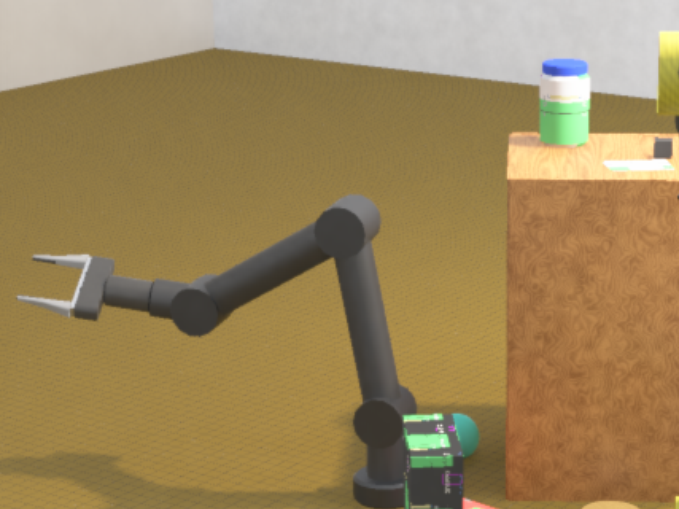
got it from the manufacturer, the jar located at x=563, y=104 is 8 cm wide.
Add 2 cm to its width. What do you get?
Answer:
That would be 10 cm.
